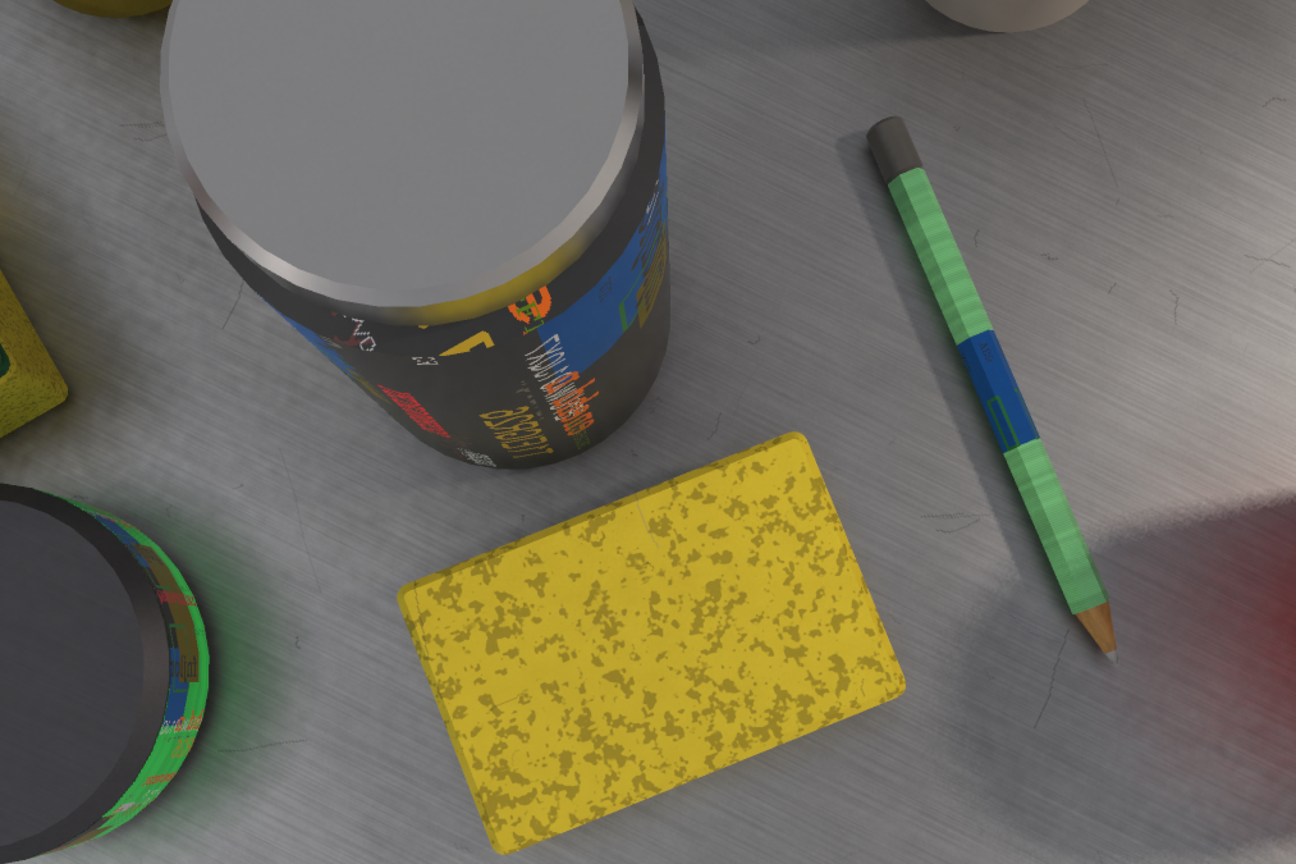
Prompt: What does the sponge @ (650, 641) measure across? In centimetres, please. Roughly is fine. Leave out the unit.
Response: 6

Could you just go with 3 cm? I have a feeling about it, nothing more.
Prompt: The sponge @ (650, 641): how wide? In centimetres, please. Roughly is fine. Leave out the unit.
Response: 6

